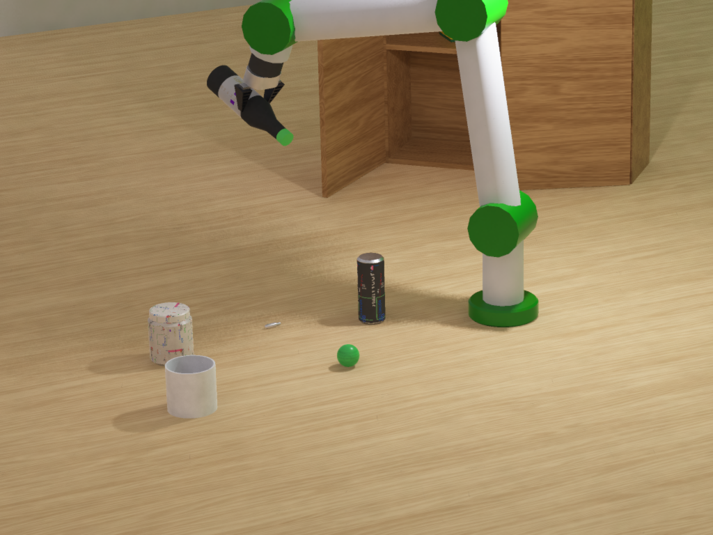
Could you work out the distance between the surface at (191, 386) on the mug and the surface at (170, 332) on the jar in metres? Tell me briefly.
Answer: I get 0.25 m.
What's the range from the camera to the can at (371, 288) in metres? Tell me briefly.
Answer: The can at (371, 288) sits about 4.51 m away.
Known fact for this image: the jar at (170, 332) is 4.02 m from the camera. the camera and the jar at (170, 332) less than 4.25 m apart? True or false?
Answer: true
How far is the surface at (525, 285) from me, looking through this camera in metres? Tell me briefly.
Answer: Depth: 4.38 m.
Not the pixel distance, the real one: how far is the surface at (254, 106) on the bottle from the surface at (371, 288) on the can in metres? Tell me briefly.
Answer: It comes to 0.41 m.
